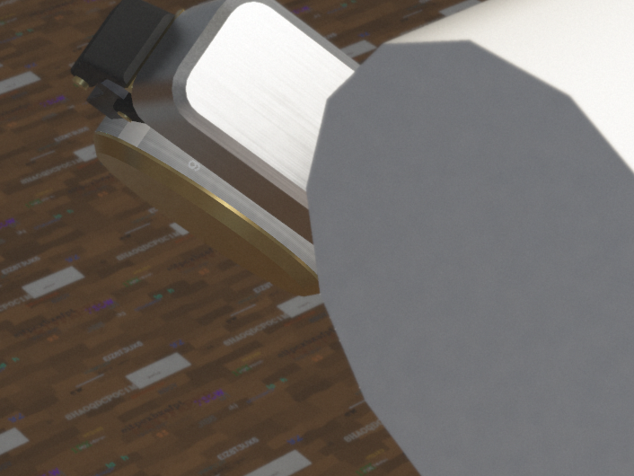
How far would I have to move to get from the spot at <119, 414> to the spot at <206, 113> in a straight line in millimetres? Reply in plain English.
Measured in 3D, the distance from the spot at <119, 414> to the spot at <206, 113> is 1554 mm.

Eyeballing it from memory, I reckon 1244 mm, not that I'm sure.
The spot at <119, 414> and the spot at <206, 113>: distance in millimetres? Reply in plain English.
Taking depth into account, the spot at <119, 414> and the spot at <206, 113> are 1554 mm apart.

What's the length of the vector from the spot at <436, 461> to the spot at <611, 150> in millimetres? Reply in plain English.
Measured point to point, the spot at <436, 461> and the spot at <611, 150> are 78 mm apart.

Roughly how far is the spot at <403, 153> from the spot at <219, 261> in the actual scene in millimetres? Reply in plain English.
Measured in 3D, the distance from the spot at <403, 153> to the spot at <219, 261> is 1900 mm.

